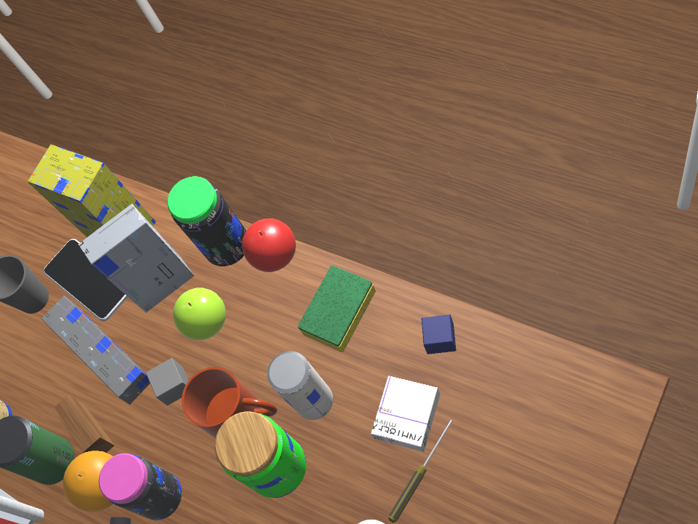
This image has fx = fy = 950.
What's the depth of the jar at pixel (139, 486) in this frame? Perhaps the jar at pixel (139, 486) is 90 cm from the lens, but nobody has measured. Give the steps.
True size ≈ 6.1 cm
Edges: (128, 509), (152, 463)
Size in pixels = √((152 − 128)² + (509 − 463)²) = 52 px
Depth = focal length × true size / size in pixels = 950 × 6.1 / 52 = 111.4 cm
